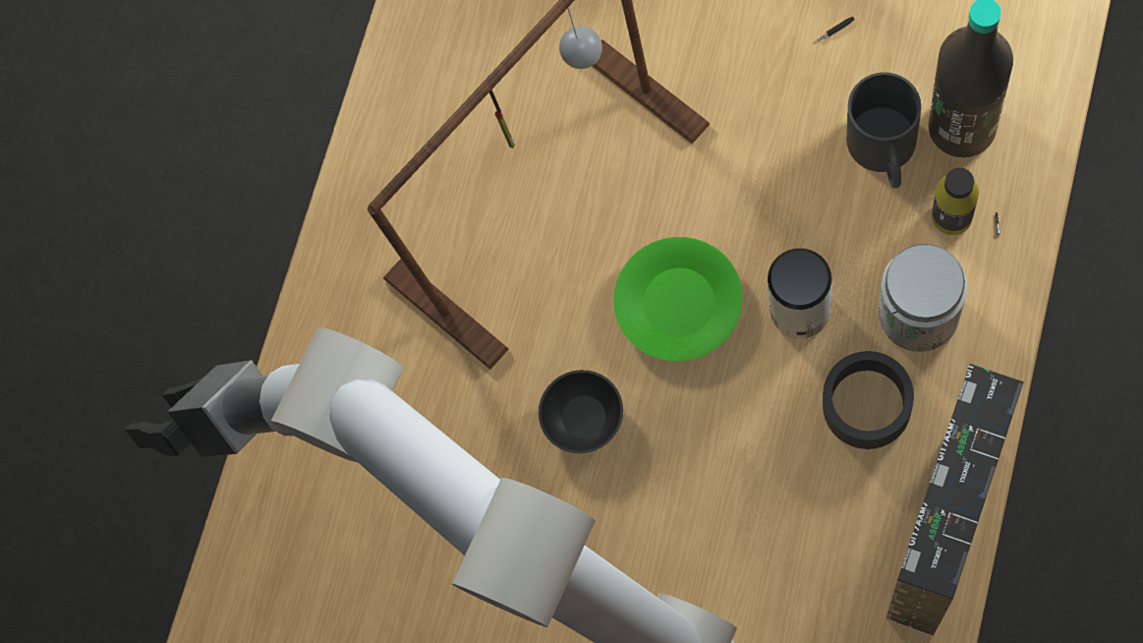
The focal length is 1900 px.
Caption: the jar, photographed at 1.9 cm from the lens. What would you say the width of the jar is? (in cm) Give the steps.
1.9 cm can't be right, so I'll go by the picture.
Distance from the camera ~ 193.1 cm
Edge pixels: (881, 287), (963, 307)
Size in the image = sqrt((963 - 881)**2 + (307 - 287)**2) = 84 px
Actual size = distance from the camera * size in the image / focal length = 193.1 * 84 / 1900 = 8.5 cm
